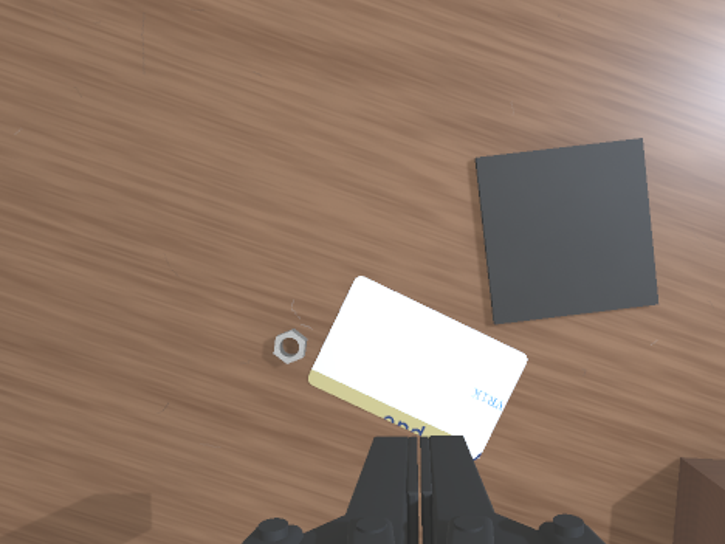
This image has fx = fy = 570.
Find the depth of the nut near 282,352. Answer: approximately 25.4 cm
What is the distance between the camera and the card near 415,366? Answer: approximately 25.5 cm
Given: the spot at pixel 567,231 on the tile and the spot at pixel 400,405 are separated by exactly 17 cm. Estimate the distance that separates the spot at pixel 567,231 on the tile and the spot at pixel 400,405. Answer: 17 cm
